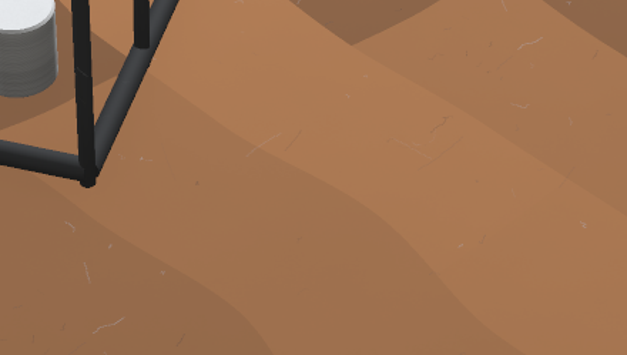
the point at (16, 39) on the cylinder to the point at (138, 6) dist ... 0.037 m
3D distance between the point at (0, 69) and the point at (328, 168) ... 0.098 m
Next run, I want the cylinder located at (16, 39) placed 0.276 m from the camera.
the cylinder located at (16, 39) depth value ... 0.625 m
